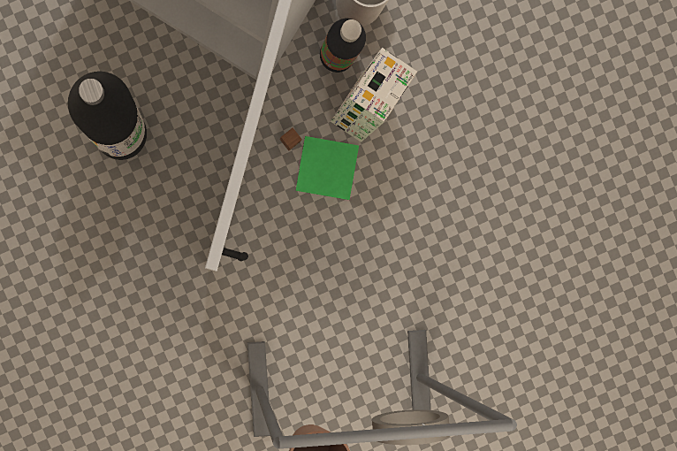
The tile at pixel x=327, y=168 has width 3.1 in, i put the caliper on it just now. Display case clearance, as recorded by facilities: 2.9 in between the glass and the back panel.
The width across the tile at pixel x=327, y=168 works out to 3.1 in.
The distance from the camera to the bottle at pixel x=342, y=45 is 40.5 in.
